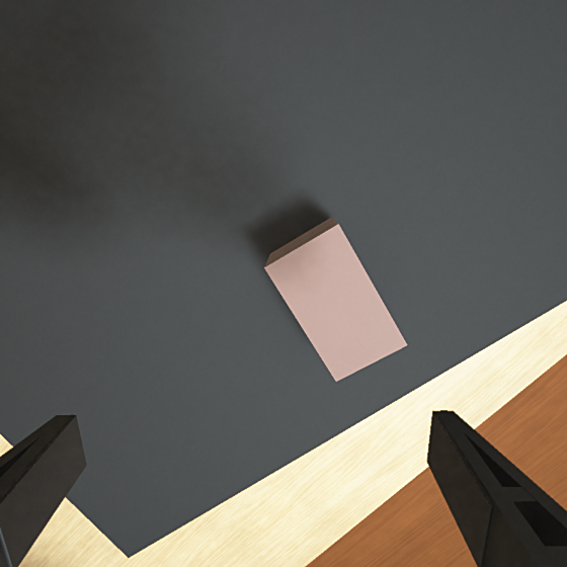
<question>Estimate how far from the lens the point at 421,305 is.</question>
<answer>It's roughly 24.8 centimetres from the lens.</answer>
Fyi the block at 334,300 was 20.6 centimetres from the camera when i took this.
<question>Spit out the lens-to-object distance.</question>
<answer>The camera is 20.6 centimetres from the block at 334,300.</answer>
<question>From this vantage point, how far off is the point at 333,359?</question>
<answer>21.5 centimetres.</answer>
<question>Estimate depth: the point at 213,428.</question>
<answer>28 centimetres from the camera.</answer>
